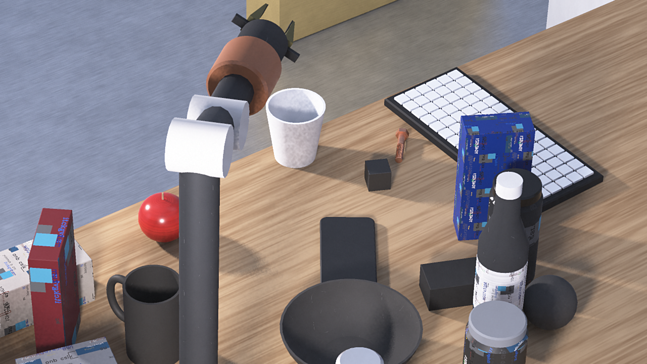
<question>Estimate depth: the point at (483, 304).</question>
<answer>Approximately 235 cm</answer>
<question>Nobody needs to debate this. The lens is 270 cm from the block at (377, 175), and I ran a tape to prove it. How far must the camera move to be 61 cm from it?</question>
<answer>209 cm</answer>
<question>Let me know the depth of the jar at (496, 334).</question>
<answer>Approximately 231 cm</answer>
